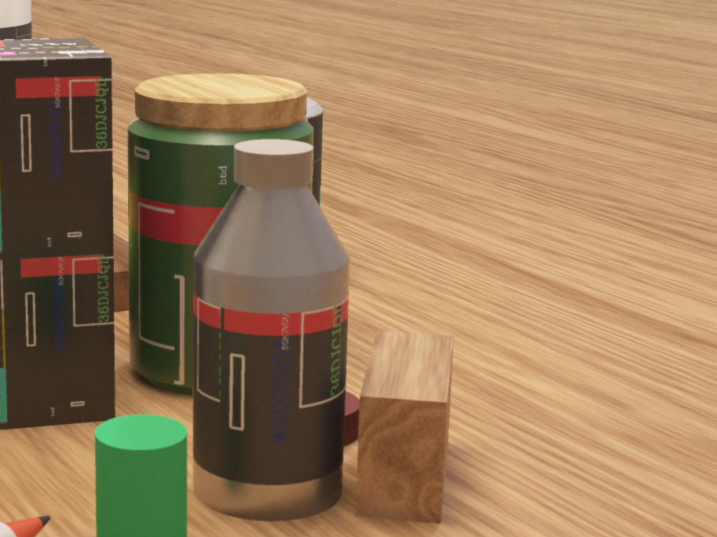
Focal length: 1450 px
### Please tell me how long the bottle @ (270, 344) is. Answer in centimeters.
14.6cm

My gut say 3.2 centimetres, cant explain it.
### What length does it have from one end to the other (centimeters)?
14.6cm

